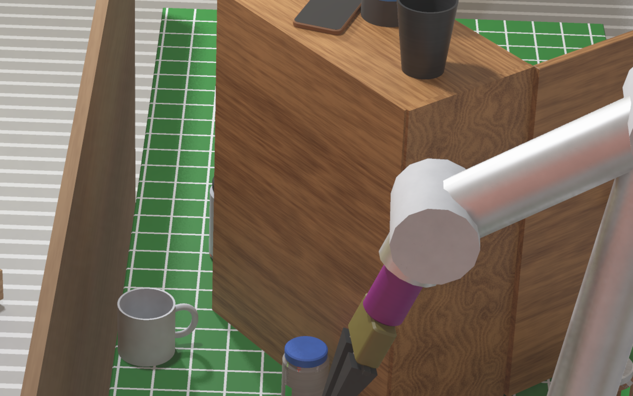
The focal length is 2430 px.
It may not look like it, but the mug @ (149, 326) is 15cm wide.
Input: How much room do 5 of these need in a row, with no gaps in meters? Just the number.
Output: 0.75
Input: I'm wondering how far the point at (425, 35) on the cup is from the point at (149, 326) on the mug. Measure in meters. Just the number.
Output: 0.81
